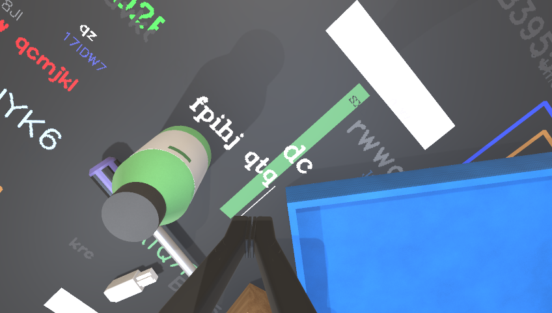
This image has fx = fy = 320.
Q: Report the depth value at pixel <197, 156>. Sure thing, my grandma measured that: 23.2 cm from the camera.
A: 23.2 cm
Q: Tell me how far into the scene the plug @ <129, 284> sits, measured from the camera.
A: roughly 29.6 cm
